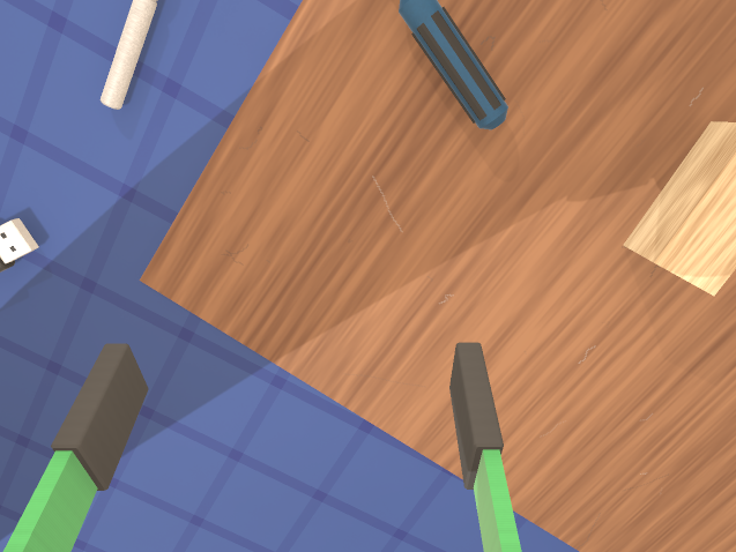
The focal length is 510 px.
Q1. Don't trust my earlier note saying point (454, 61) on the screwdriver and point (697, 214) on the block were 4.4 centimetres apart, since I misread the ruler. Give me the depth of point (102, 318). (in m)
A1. 0.195 m

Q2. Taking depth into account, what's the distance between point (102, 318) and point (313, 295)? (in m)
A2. 0.082 m

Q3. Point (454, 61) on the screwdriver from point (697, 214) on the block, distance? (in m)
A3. 0.086 m

